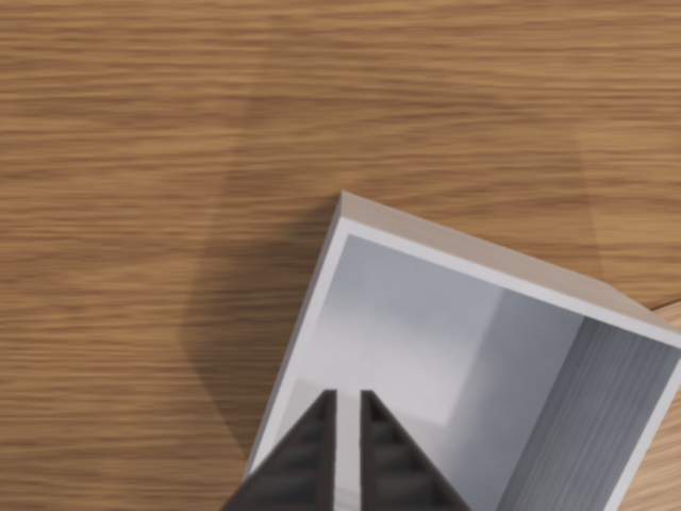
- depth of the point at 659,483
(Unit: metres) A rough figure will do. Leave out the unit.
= 0.22
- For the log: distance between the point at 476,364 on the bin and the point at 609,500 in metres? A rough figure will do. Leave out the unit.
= 0.06
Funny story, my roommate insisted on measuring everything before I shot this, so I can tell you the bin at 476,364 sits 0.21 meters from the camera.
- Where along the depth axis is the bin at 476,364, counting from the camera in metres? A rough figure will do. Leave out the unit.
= 0.21
